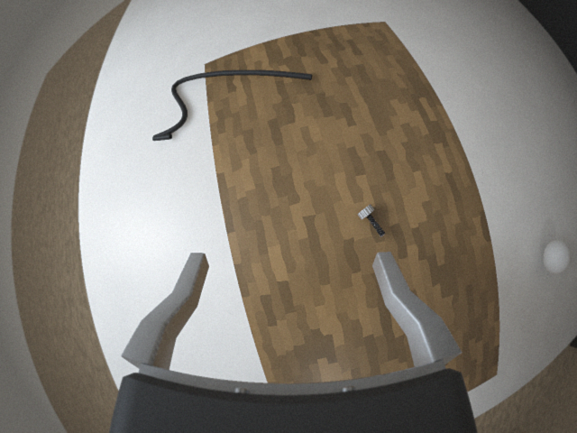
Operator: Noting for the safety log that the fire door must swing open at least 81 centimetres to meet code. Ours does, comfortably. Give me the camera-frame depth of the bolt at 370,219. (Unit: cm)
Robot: 18 centimetres
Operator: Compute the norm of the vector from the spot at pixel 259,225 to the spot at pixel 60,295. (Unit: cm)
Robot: 236 centimetres
